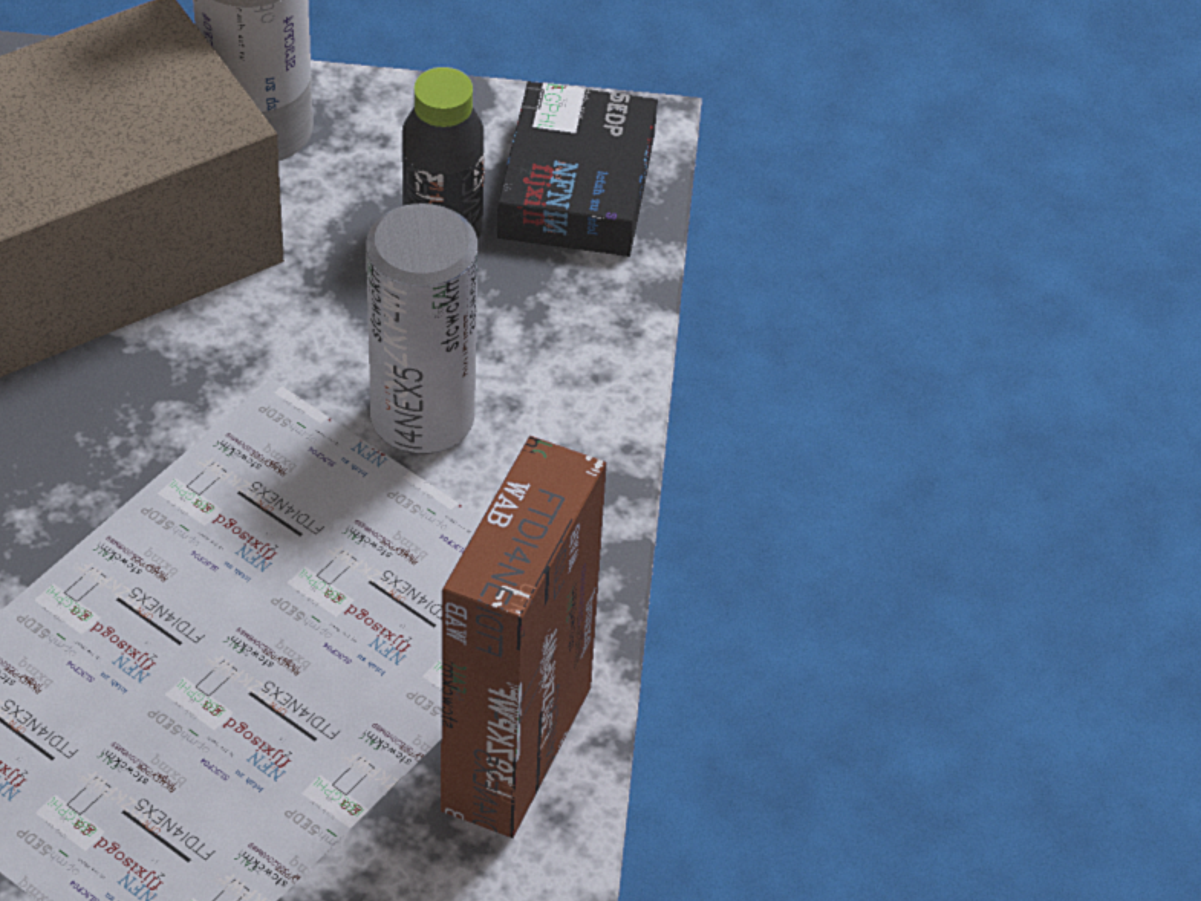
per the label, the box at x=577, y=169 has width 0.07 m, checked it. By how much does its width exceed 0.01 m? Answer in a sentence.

It works out to 0.06 m.

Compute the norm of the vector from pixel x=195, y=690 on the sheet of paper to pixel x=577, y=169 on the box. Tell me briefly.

Straight line: 0.35 m.

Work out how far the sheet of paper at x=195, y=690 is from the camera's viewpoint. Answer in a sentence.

That's 1.4 m.

